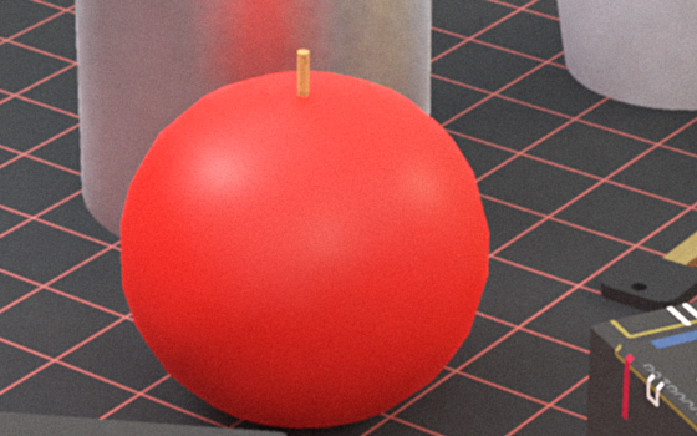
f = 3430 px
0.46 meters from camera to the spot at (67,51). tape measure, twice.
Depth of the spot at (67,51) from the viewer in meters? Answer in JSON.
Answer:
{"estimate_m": 0.46}
